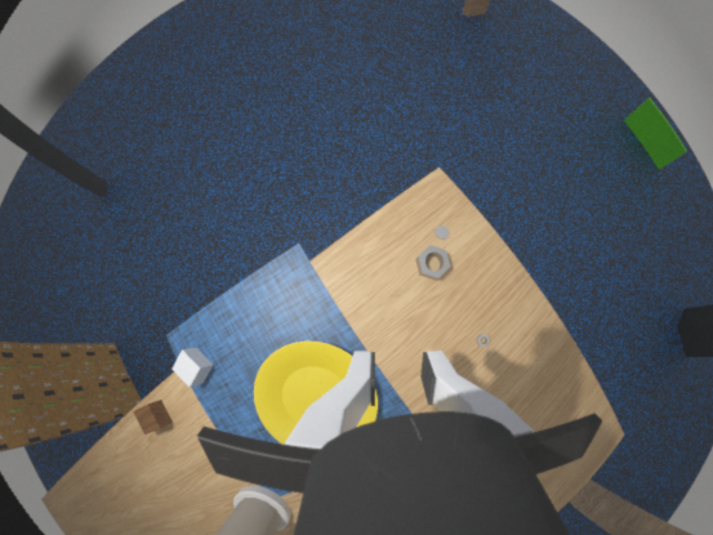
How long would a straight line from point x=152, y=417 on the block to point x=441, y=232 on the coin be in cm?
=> 52 centimetres
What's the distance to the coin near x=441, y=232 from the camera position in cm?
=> 36 centimetres
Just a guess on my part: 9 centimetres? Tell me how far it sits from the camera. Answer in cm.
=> 36 centimetres
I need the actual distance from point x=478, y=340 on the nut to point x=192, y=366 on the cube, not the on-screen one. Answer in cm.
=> 38 centimetres
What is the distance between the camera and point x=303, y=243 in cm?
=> 116 centimetres
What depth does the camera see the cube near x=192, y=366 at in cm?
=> 31 centimetres
